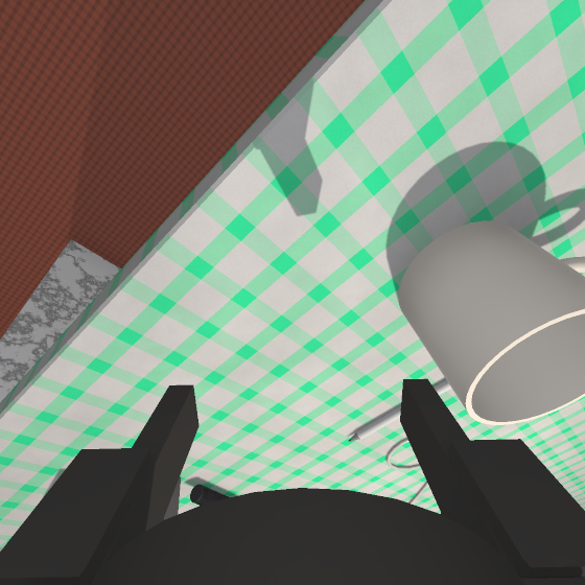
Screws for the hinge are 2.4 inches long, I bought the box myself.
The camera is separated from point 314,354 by 9.8 inches.
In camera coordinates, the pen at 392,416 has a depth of 12.2 inches.
